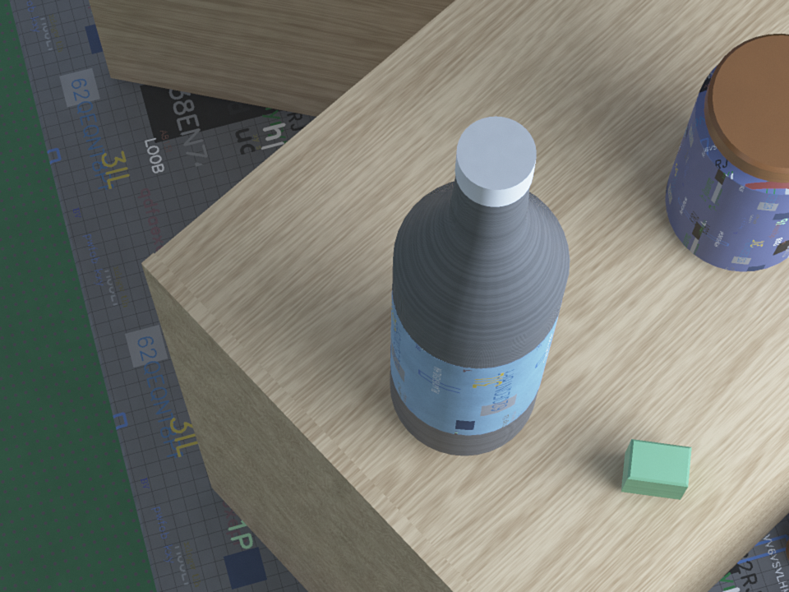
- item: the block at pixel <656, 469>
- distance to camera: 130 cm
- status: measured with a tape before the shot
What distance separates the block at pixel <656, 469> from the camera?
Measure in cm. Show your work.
Distance ~ 130.0 cm (given)
Answer: 130.0 cm
